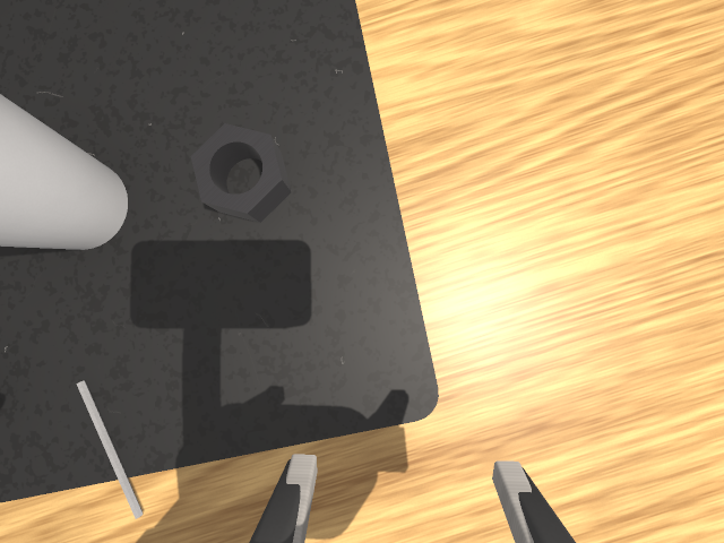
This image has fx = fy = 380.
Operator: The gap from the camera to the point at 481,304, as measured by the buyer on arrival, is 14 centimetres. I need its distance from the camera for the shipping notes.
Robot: 14 centimetres
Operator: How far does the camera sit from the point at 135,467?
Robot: 14 centimetres
